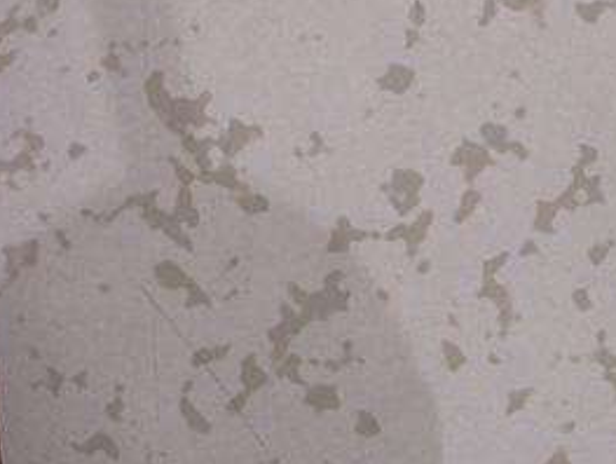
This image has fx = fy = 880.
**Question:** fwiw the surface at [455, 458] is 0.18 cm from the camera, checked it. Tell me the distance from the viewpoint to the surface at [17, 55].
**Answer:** 0.162m

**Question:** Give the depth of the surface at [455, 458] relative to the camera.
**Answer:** I think there's been a mix-up: it looks like 0.176m, not 0.18 cm.

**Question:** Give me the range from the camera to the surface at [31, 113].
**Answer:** 0.163m

